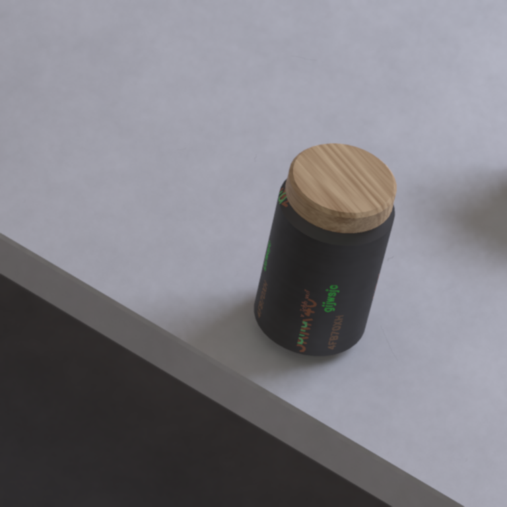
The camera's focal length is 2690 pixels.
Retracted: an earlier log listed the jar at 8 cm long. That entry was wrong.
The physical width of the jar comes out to 6 cm.
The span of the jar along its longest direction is 12 cm.
